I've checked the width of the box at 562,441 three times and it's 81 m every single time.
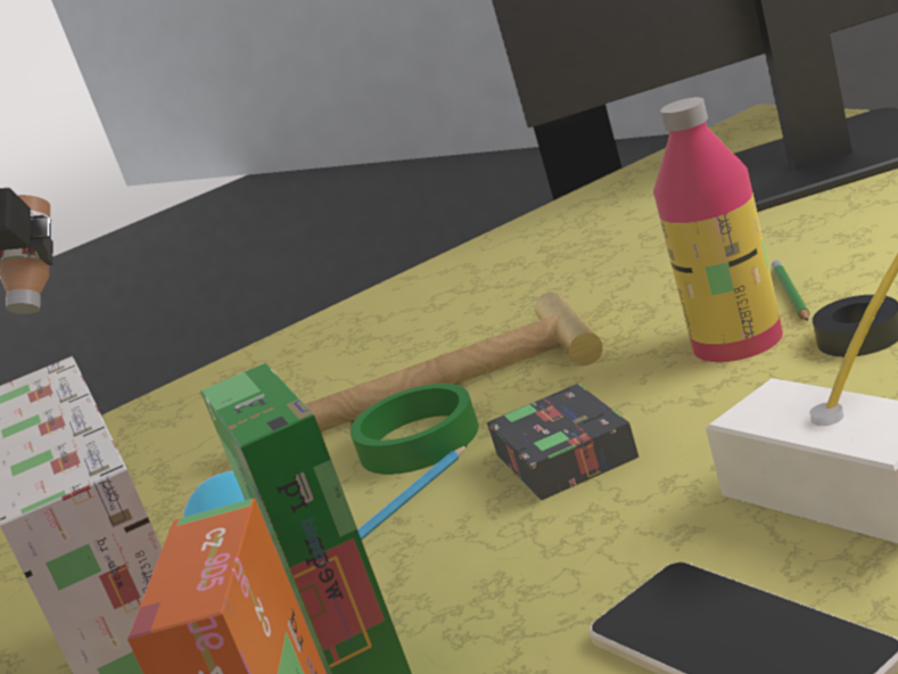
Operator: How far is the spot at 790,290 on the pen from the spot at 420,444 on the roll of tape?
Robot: 310 mm
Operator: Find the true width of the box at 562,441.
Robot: 81 m can't be right. It looks like about 81 mm.
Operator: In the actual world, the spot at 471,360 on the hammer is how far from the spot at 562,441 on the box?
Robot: 206 mm
